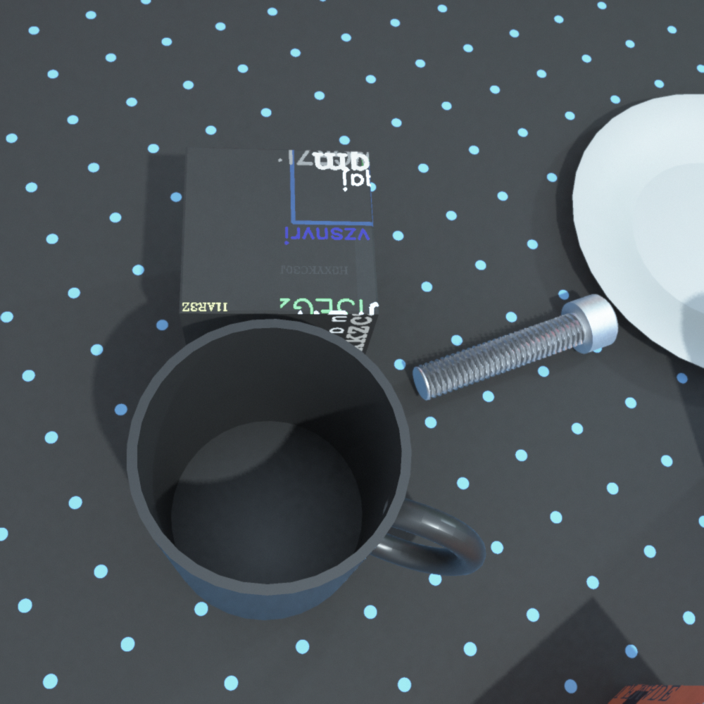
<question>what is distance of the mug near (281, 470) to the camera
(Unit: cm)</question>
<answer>33.7 cm.</answer>
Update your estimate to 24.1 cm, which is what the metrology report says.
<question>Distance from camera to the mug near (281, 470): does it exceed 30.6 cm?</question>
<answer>No.</answer>
